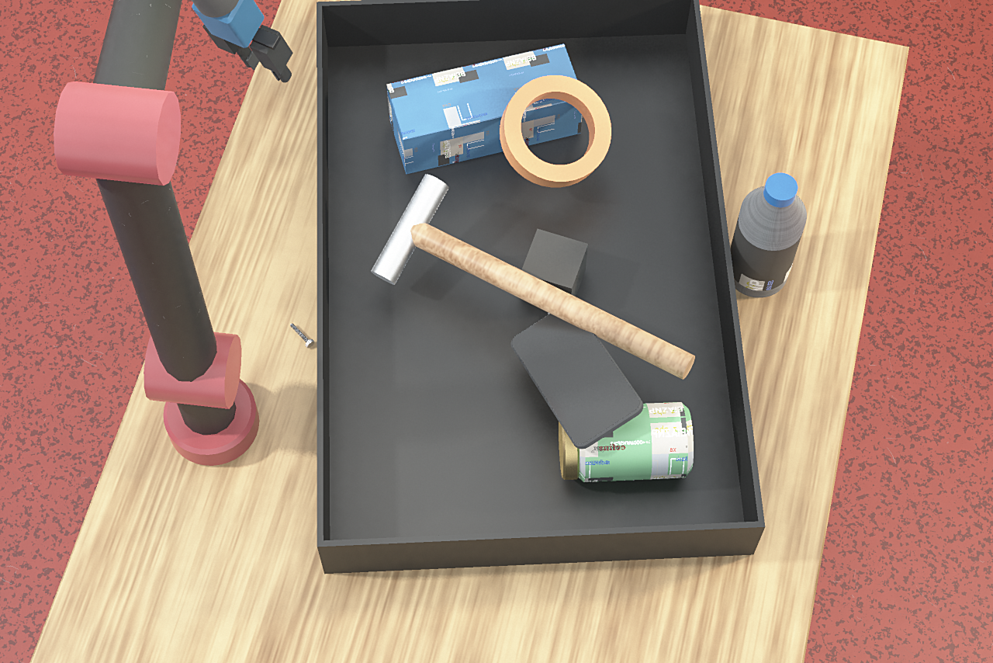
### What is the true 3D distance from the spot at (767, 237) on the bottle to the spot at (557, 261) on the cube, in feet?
The direct distance between the spot at (767, 237) on the bottle and the spot at (557, 261) on the cube works out to 0.7 ft.

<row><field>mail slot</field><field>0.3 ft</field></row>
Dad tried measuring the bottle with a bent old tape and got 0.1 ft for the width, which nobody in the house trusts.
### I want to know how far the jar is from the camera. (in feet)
The range from the camera to the jar is 5.1 ft.

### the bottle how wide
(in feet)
The true width of the bottle is 0.2 ft.

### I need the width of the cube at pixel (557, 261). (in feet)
For the cube at pixel (557, 261), the width is 0.2 ft.

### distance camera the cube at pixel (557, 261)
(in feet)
The camera depth at the cube at pixel (557, 261) is 5.4 ft.

